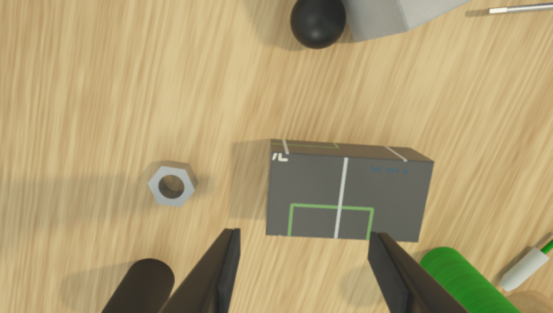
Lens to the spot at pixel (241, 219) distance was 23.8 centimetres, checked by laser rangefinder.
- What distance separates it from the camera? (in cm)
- 23.8 centimetres.
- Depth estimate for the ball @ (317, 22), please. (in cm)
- 17.7 centimetres.
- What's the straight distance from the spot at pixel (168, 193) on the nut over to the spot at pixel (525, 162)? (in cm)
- 24.3 centimetres.
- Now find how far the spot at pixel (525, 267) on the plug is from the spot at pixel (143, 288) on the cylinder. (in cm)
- 26.6 centimetres.
